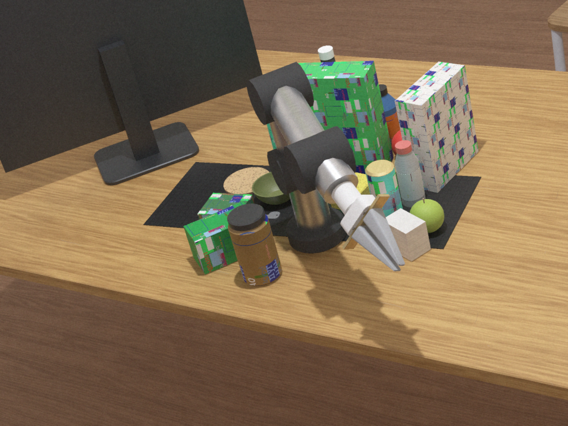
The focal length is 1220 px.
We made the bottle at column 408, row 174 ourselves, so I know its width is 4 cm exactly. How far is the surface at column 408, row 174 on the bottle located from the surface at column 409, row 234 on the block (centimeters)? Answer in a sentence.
A string stretched from the surface at column 408, row 174 on the bottle to the surface at column 409, row 234 on the block would measure 15 cm.
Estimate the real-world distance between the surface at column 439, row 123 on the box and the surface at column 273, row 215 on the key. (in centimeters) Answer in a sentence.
A string stretched from the surface at column 439, row 123 on the box to the surface at column 273, row 215 on the key would measure 34 cm.
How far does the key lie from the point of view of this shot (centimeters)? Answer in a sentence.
The key has a depth from the camera of 222 cm.
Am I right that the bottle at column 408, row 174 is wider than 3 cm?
yes
